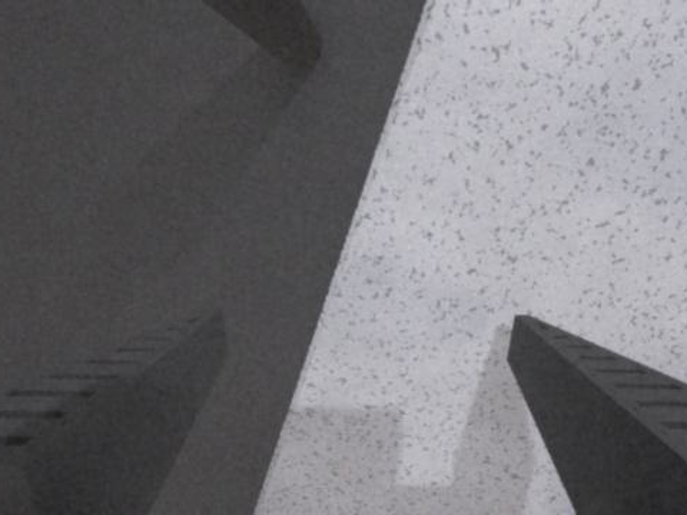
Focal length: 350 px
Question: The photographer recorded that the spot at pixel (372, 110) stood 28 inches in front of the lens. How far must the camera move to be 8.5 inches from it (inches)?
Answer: 19.5 inches

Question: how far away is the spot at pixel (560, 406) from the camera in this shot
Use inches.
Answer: 3.1 inches

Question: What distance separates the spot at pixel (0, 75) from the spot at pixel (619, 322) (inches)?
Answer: 43.1 inches

